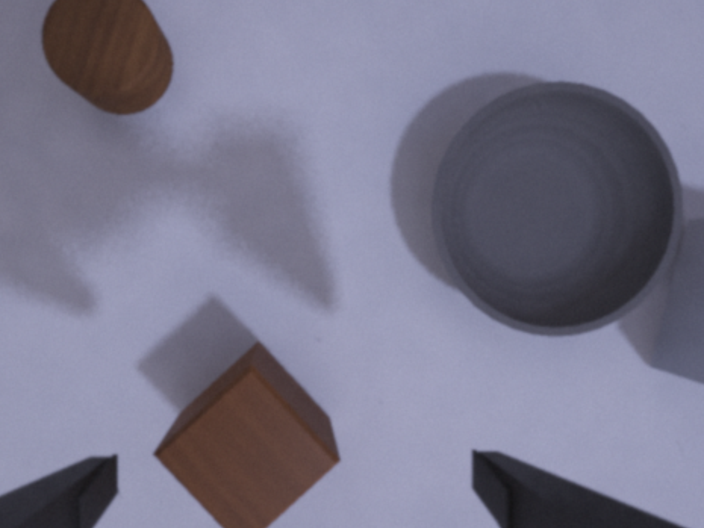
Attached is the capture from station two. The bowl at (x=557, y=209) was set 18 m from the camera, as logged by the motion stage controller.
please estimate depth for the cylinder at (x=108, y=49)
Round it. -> around 14 cm
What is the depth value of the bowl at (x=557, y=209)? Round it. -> I think there's been a mix-up: it looks like 18 cm, not 18 m.
